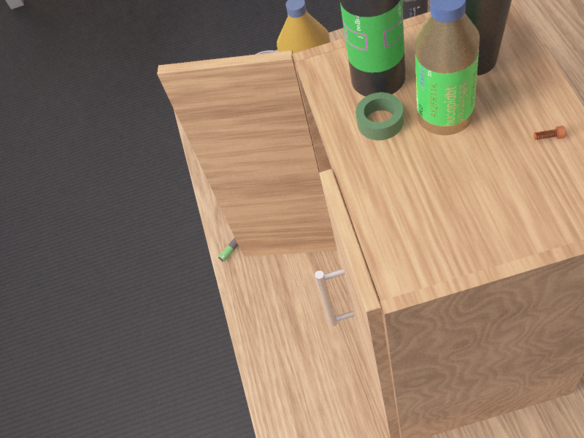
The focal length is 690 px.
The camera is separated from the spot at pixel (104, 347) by 2181 mm.
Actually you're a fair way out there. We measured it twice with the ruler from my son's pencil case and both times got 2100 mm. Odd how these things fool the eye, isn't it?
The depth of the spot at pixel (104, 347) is 2100 mm.
